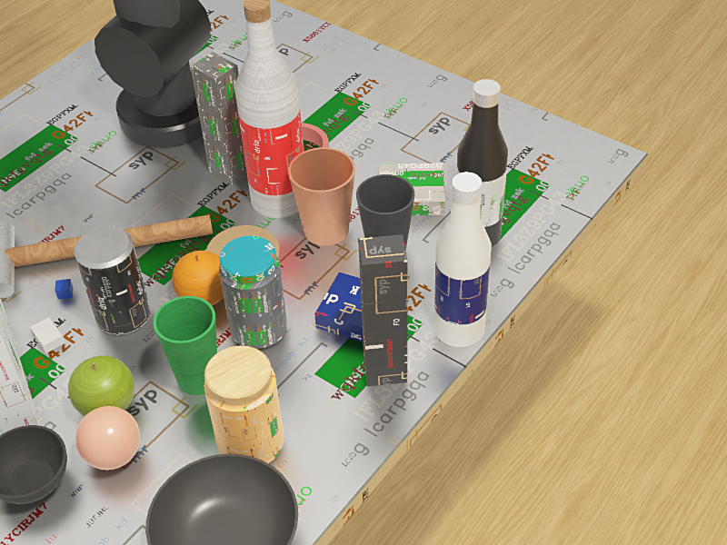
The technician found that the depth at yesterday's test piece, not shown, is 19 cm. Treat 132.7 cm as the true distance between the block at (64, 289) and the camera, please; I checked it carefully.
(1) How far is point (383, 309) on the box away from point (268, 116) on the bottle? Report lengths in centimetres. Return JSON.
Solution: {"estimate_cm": 30.9}
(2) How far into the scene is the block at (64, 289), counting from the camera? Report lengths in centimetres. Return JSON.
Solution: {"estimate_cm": 132.7}
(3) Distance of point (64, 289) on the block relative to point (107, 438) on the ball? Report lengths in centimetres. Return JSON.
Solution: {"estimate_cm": 27.2}
